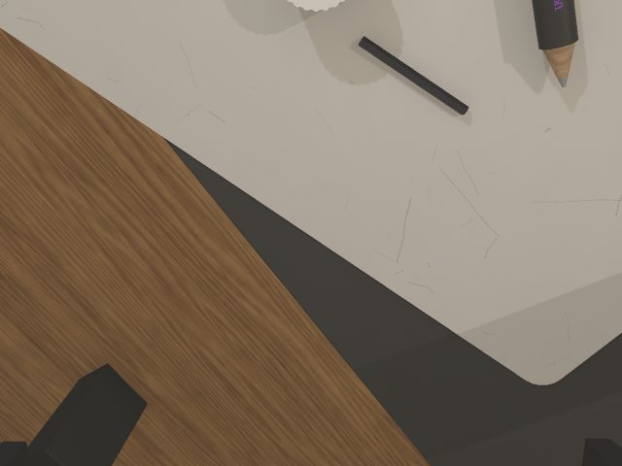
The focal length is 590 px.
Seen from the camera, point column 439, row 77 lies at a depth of 291 millimeters.
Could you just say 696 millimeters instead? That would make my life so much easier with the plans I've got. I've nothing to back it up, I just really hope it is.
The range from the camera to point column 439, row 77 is 291 millimeters.
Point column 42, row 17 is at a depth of 313 millimeters.
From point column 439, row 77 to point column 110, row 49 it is 175 millimeters.
